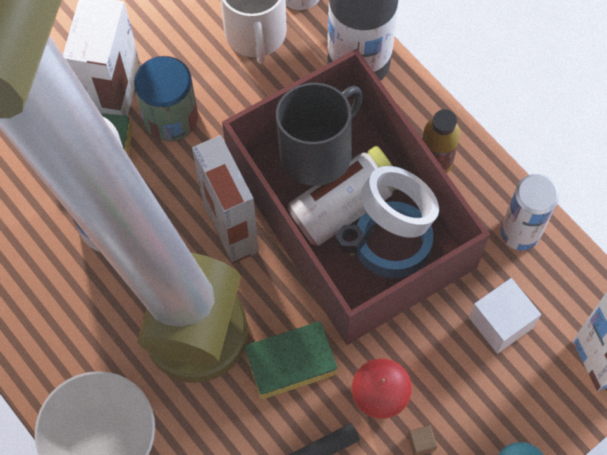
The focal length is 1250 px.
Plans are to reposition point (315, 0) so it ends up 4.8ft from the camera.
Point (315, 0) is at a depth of 5.7ft.
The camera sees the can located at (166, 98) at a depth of 5.2ft.
